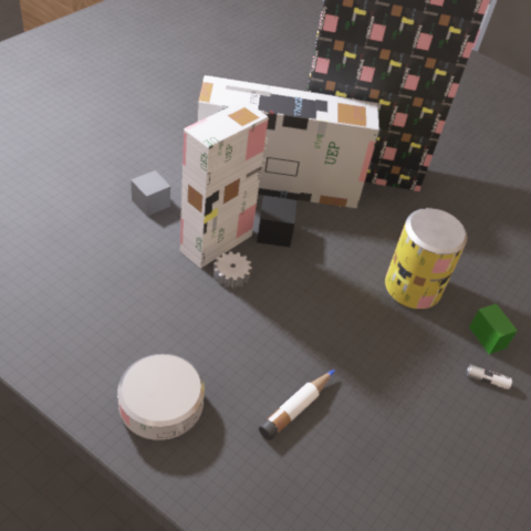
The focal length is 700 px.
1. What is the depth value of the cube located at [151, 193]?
87.6 cm
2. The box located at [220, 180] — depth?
77 cm
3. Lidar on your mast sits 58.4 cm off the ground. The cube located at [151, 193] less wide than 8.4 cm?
Yep
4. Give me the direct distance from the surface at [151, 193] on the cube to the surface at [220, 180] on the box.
14.7 cm
